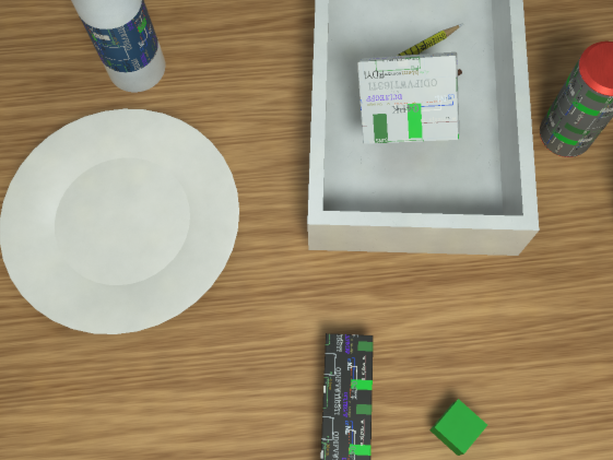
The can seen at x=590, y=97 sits 0.66 m from the camera.
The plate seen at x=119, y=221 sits 0.751 m from the camera.
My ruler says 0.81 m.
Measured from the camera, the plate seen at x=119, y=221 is 0.81 m away.
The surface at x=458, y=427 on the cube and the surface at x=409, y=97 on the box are 0.309 m apart.
